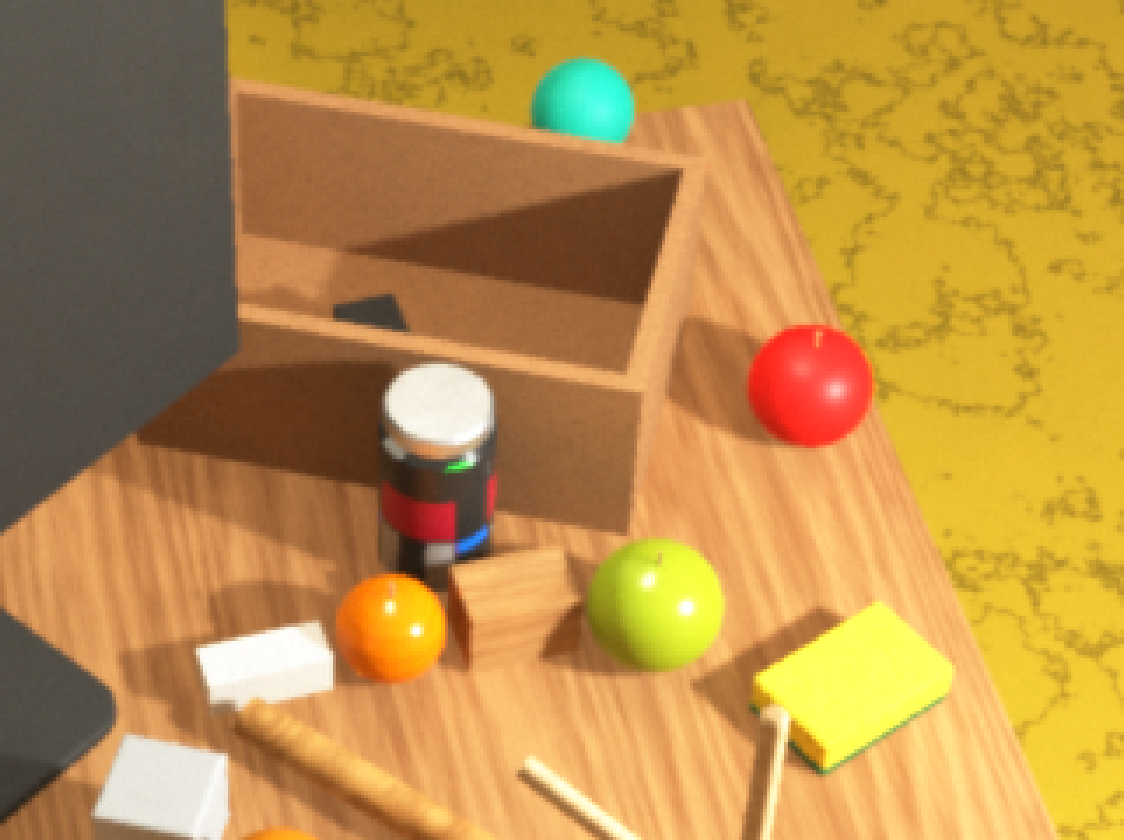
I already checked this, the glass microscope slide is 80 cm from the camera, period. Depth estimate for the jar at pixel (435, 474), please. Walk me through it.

Real size ~ 6.4 cm
Edge pixels: (379, 477), (495, 477)
Size in pixels = 495 - 379 = 116 px
Focal length ~ 3110 px
Distance = focal length * real size / size in pixels = 3110 * 6.4 / 116 = 171.6 cm
